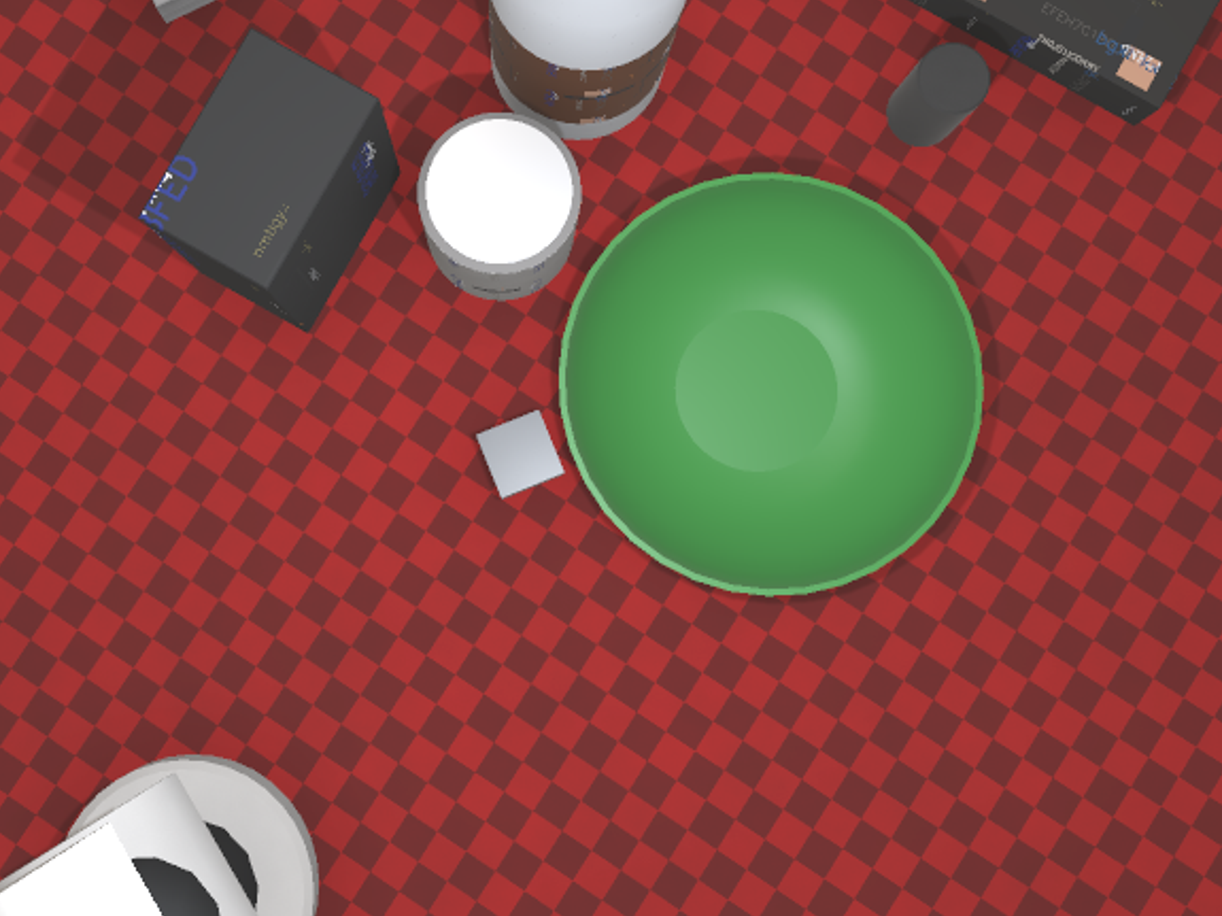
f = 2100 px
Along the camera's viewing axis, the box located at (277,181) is 88 centimeters out.
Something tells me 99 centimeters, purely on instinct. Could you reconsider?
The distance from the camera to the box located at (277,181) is 88 centimeters.
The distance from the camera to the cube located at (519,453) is 100 centimeters.
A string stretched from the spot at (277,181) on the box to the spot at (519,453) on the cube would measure 21 centimeters.
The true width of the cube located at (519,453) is 3 centimeters.
